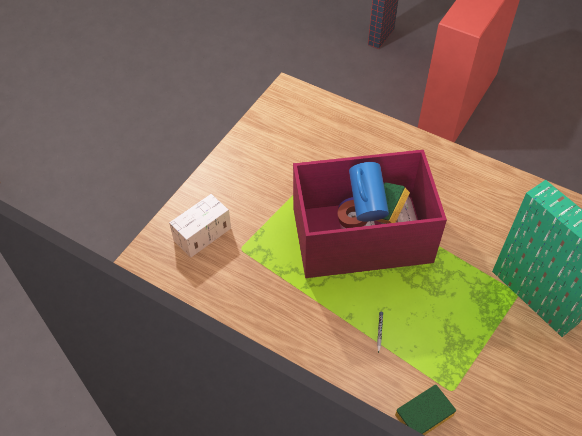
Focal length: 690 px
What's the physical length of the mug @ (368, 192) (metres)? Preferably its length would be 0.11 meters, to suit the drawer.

Roughly 0.13 meters

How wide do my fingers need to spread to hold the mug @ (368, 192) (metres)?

Roughly 0.07 meters

